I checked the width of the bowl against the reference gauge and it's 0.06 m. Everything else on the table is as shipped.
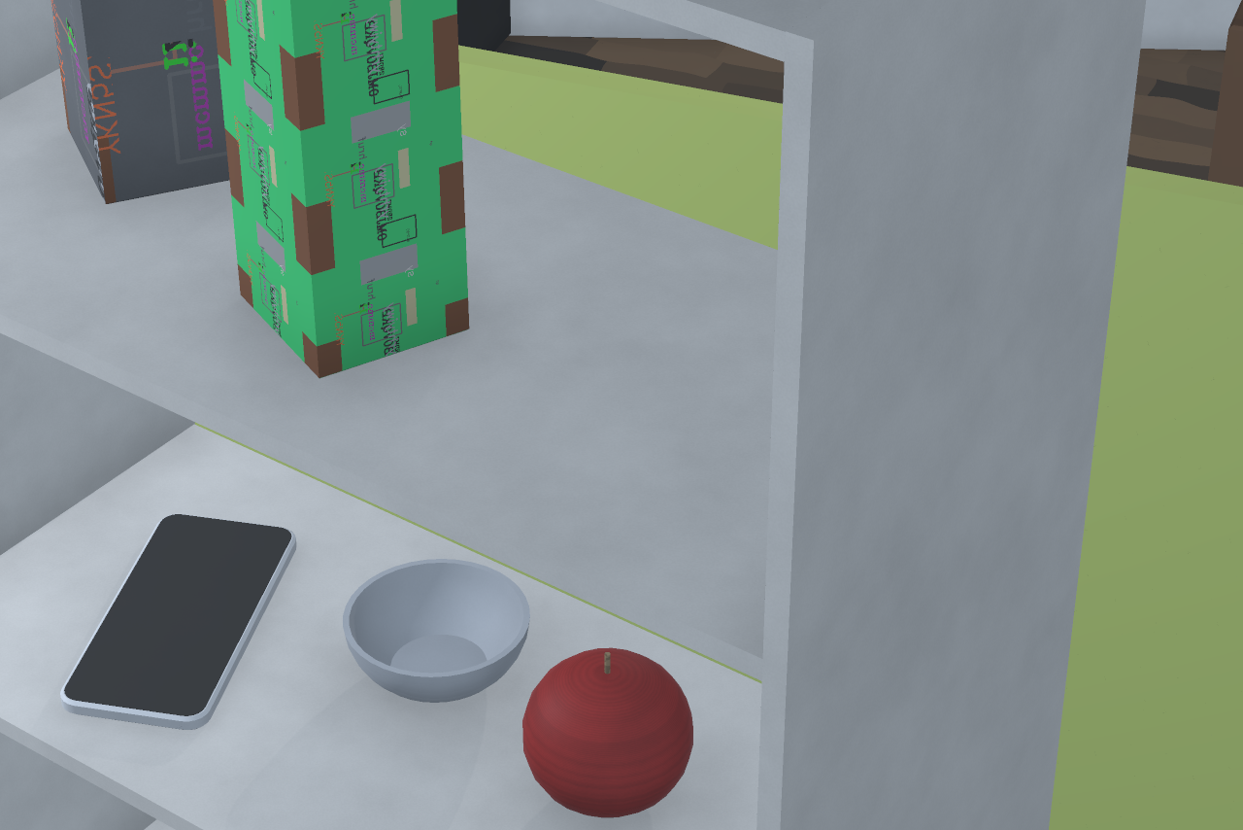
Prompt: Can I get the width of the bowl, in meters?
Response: 0.06 m

